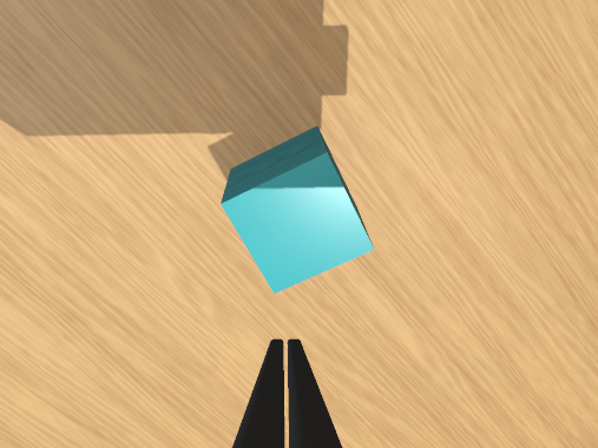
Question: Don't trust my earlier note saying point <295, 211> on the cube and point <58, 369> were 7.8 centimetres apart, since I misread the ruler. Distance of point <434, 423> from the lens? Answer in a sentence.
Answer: Along the camera's viewing axis, point <434, 423> is 29.5 centimetres out.

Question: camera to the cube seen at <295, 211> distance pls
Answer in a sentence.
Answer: The depth of the cube seen at <295, 211> is 18.7 centimetres.

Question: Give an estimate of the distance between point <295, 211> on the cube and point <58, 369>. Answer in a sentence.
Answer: The vector from point <295, 211> on the cube to point <58, 369> has a length of 17.7 centimetres.

